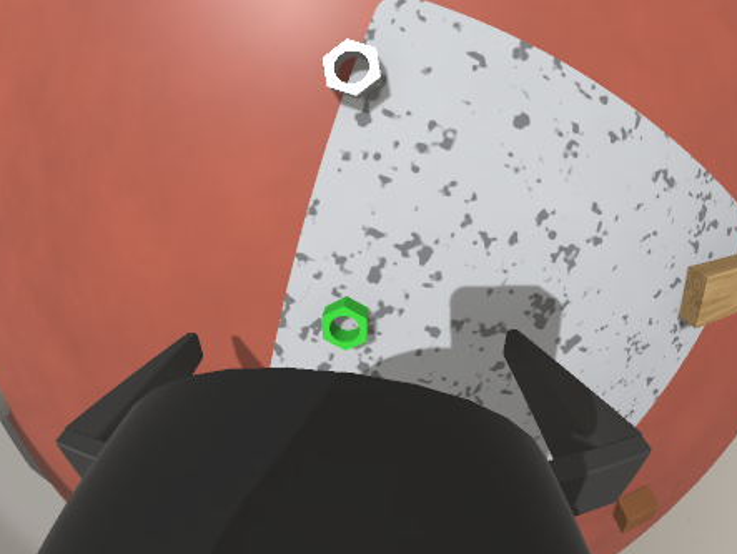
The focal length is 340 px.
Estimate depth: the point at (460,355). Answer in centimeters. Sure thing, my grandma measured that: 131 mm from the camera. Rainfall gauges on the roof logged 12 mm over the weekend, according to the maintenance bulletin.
13.1 cm
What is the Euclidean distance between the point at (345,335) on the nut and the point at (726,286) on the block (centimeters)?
17.9 cm
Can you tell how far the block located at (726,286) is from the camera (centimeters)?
9.5 cm
